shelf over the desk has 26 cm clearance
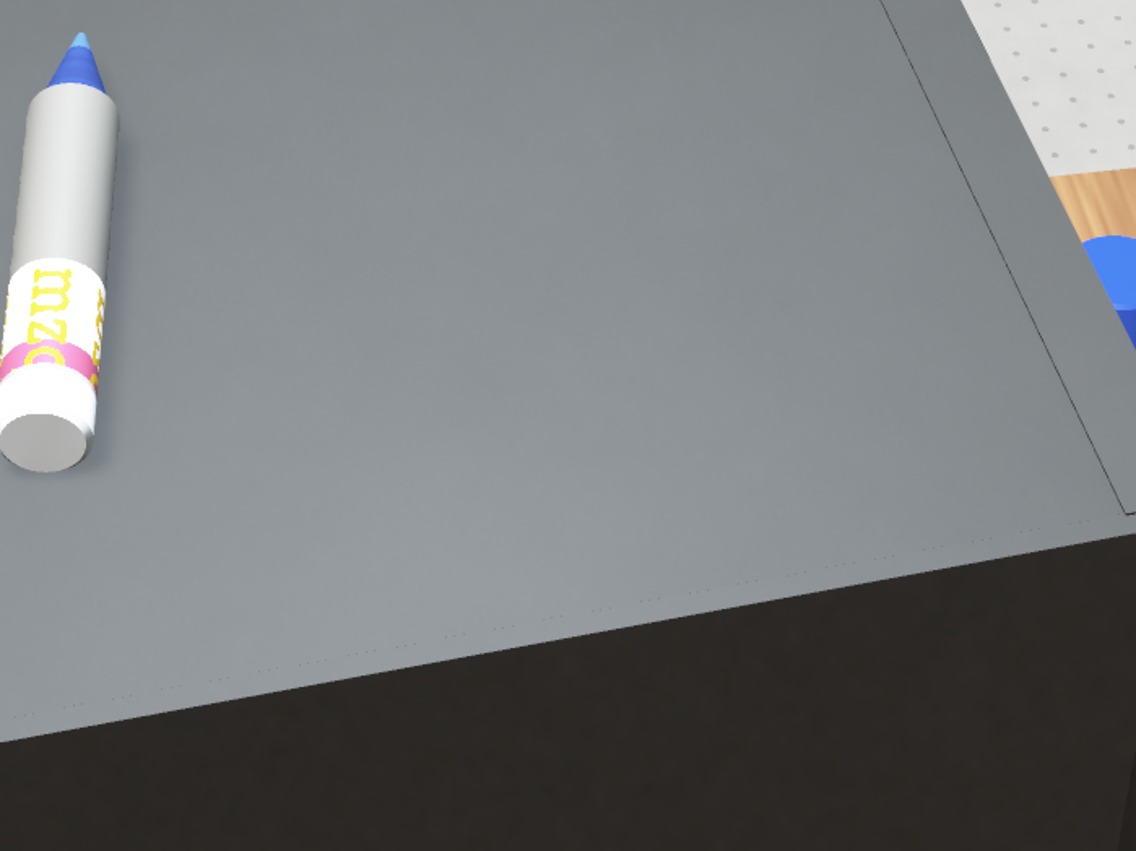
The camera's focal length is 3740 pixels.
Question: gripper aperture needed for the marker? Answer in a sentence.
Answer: That'd be about 1.4 cm.

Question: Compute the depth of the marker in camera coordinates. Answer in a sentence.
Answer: Its depth is about 54.6 cm.

